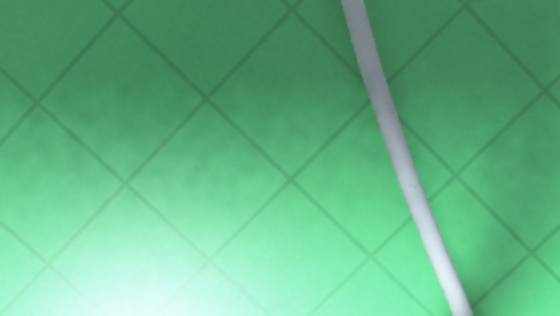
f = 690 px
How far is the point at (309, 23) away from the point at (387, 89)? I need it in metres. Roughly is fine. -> It's about 0.02 meters.
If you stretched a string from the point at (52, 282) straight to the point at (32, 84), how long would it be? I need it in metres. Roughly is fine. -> I get 0.04 meters.
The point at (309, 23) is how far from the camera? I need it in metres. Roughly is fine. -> Its depth is about 0.14 meters.
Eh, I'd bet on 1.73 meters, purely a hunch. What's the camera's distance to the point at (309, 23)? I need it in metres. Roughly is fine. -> 0.14 meters or so.
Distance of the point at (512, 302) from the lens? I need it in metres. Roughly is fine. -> I'd estimate 0.16 meters.
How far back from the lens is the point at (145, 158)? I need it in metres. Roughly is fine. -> It's 0.14 meters away.
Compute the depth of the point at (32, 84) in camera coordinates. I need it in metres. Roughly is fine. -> Depth: 0.13 meters.
